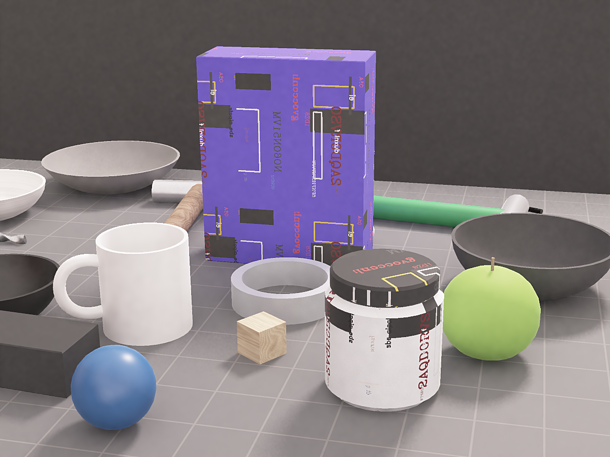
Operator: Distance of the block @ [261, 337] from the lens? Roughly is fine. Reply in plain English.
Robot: It's 73 cm away.
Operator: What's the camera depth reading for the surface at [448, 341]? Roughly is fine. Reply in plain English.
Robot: It's about 77 cm away.
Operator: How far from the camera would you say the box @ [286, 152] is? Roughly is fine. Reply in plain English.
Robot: Roughly 89 cm.
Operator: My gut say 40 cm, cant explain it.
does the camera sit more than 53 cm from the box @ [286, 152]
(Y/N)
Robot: Y
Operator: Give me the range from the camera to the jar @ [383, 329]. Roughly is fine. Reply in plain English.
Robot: About 64 cm.
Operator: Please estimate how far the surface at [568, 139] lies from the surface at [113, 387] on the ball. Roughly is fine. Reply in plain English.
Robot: Looks like 94 cm.
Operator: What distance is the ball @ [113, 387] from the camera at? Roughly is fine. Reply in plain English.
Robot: Its depth is about 62 cm.
